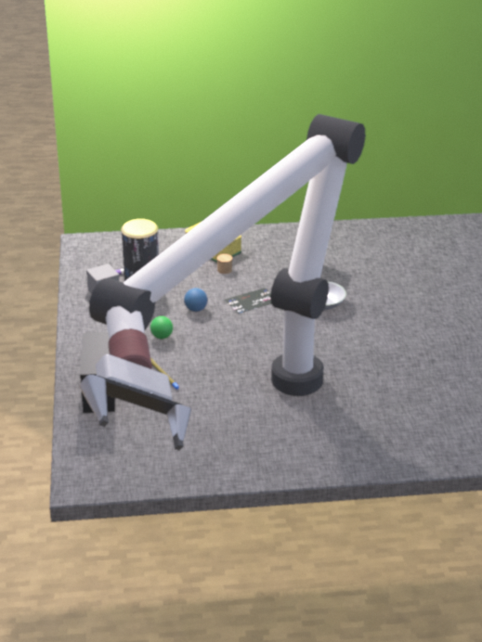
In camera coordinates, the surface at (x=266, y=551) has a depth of 2.88 metres.
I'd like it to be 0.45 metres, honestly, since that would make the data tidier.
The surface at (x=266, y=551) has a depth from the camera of 2.88 metres.
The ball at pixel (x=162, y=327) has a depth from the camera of 2.1 metres.
